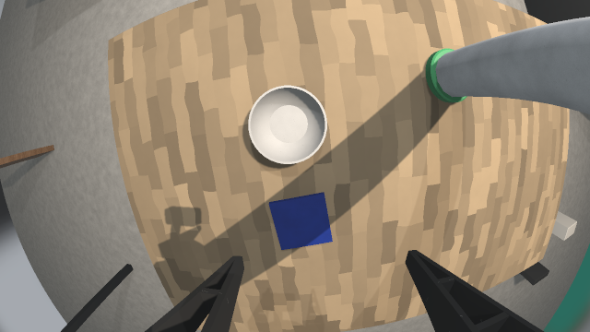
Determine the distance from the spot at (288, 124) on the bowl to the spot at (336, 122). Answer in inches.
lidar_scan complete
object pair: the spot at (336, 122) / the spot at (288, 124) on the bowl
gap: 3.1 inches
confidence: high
3.1
